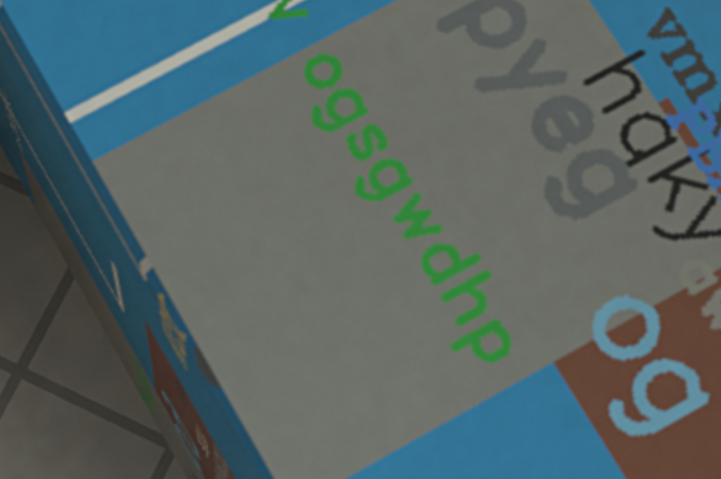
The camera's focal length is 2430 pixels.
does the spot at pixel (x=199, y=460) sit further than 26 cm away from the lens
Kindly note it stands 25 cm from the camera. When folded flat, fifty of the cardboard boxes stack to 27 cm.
No
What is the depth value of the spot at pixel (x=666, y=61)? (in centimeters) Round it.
21
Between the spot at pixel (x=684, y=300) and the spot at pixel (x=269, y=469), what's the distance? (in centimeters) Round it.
4
